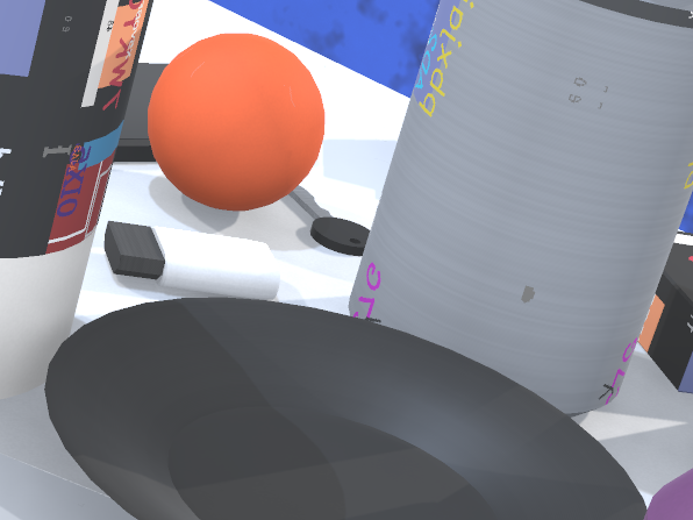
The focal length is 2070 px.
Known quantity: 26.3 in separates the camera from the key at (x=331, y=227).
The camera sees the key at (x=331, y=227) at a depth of 26.3 in.
